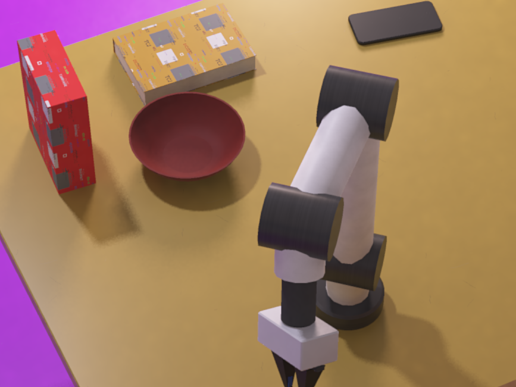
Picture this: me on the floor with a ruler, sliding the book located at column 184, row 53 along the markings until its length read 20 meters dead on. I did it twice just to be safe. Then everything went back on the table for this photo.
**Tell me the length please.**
About 0.21 meters, going by the photo. Is 20 meters a typo?

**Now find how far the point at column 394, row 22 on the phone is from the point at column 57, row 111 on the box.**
Around 0.68 meters, point to point.

